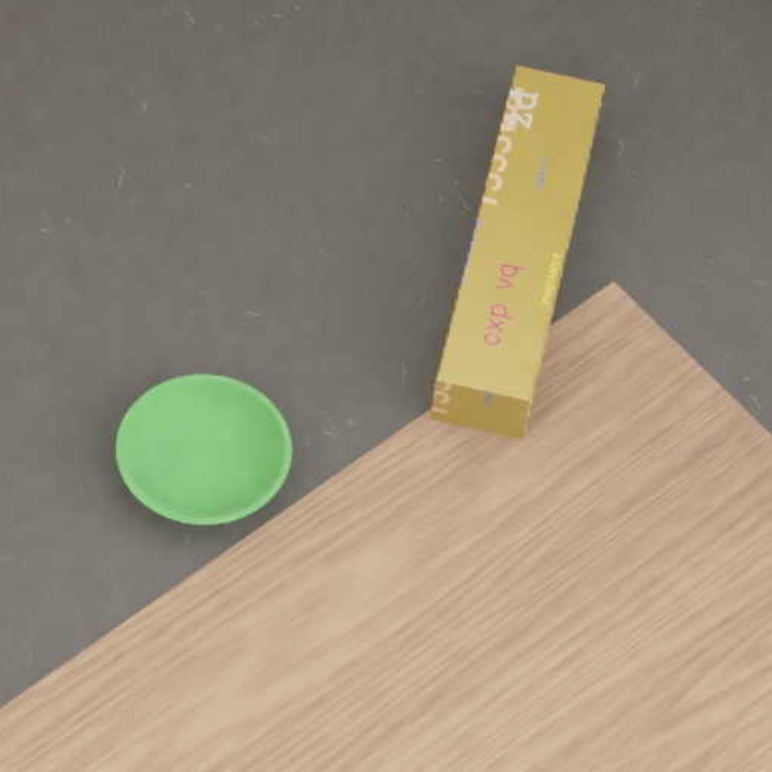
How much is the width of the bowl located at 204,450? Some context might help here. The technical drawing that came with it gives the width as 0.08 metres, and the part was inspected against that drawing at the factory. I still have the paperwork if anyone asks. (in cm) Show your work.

Actual size ≈ 8.0 cm (your figure)
There's nothing to calculate: the width is 8.0 cm.
